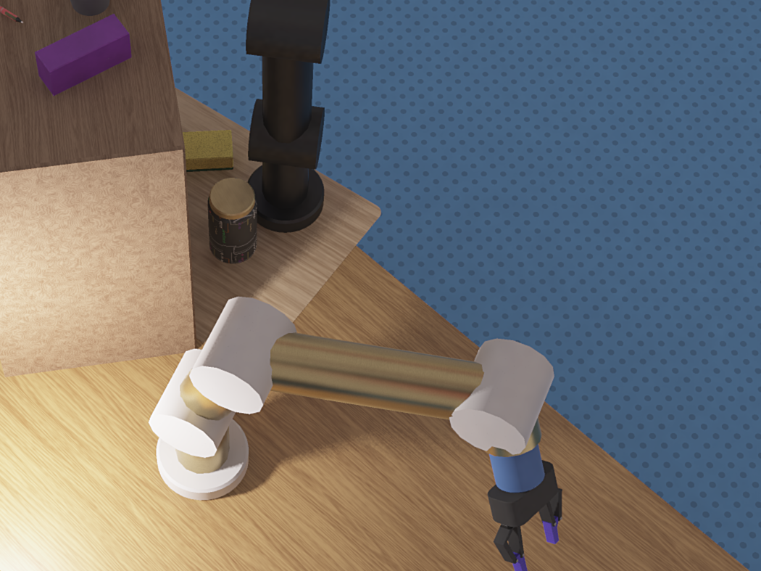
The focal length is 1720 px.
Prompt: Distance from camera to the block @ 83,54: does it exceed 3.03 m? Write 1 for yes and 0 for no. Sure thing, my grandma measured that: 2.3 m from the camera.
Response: 0

